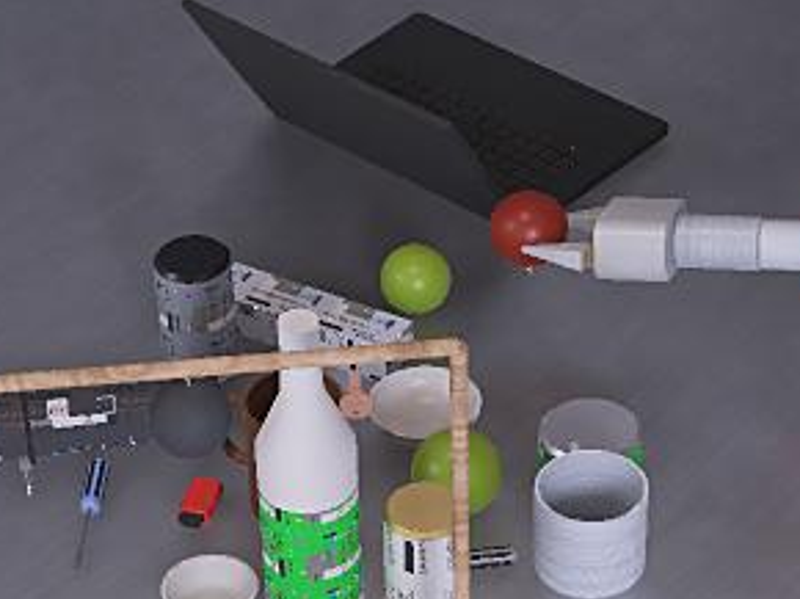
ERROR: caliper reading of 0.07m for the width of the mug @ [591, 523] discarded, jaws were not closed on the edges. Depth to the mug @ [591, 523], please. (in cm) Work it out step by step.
Actual span ≈ 8.6 cm
Opposite edges: (536, 520), (646, 520)
Apparent span = 646 - 536 = 110 px
Focal length ≈ 2880 px
Distance from the camera = focal length * actual span / apparent span = 2880 * 8.6 / 110 = 225.2 cm
